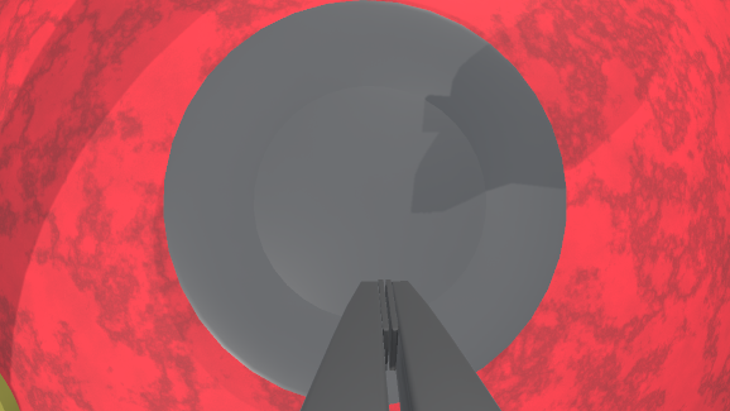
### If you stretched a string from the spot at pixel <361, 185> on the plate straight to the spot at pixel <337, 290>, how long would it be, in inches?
2.2 inches.

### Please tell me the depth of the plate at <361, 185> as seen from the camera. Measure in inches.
7.2 inches.

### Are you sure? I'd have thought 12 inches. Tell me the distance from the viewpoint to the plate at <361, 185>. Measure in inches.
7.2 inches.

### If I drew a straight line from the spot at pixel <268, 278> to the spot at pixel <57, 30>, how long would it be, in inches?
9.3 inches.

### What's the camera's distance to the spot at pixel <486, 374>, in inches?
7.7 inches.

